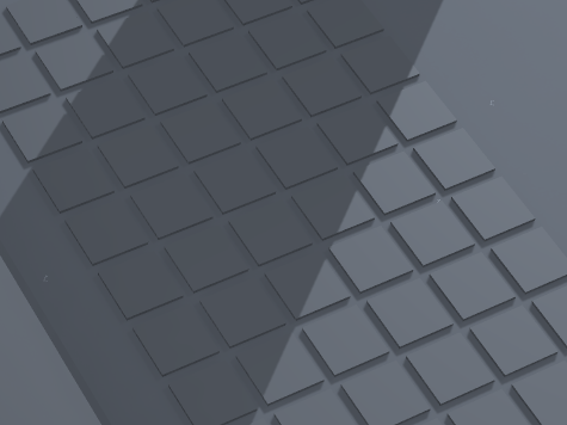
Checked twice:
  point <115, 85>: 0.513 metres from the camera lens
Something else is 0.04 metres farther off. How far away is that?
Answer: 0.553 metres
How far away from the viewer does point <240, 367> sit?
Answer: 0.464 metres
